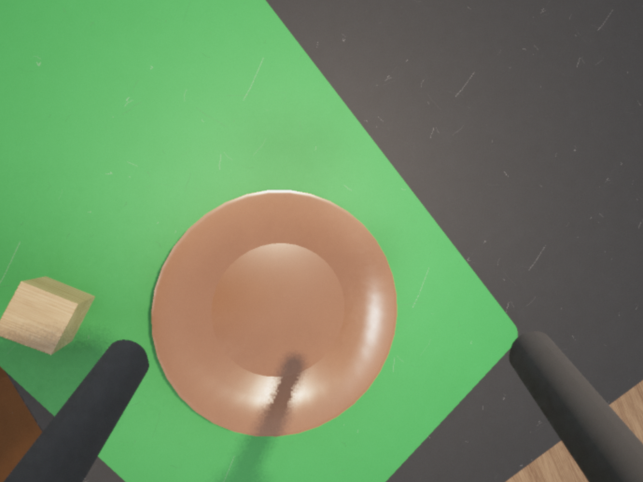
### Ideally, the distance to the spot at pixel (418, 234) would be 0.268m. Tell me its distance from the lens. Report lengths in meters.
approx. 0.364m

